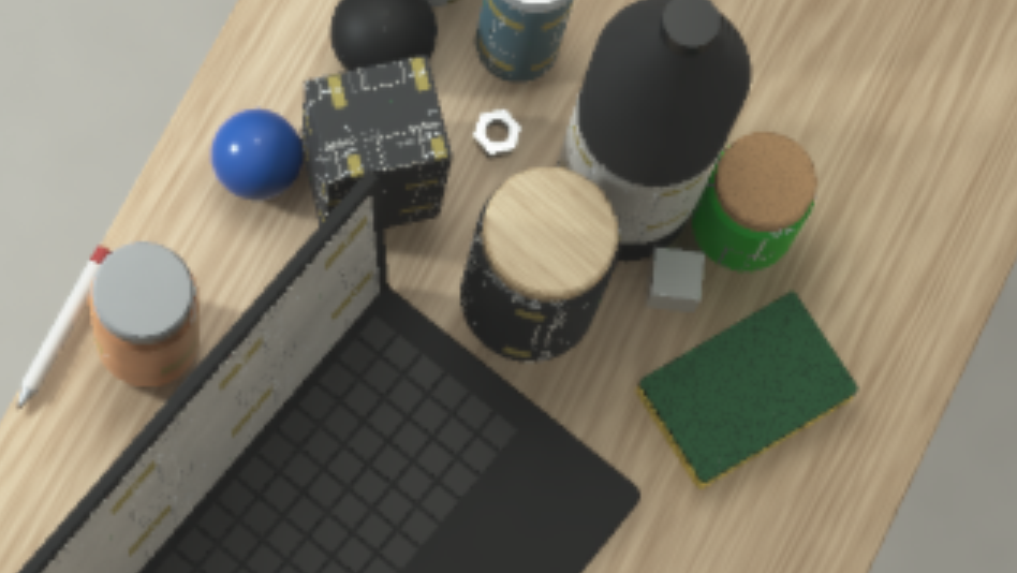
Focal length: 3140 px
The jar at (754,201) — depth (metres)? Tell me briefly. Roughly 1.85 meters from the viewpoint.
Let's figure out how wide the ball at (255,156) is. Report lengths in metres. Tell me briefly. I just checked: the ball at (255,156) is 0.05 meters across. I'll go with the given 0.05 meters.
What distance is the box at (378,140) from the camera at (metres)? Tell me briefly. 1.73 meters from the camera.
